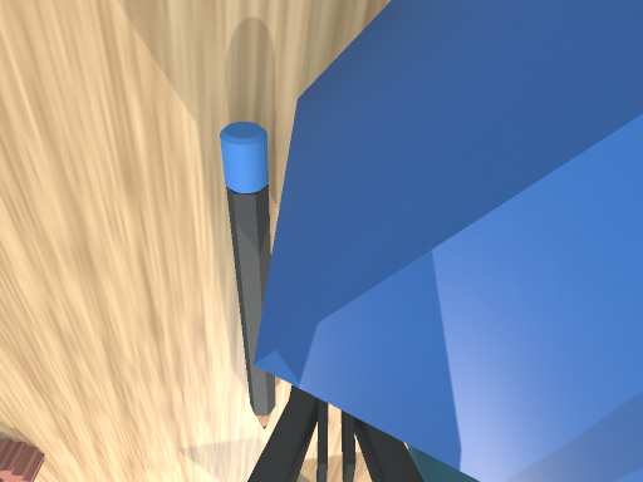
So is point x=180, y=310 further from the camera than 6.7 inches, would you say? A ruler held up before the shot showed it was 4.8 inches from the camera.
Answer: no
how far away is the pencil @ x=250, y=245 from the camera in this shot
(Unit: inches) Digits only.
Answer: 3.7
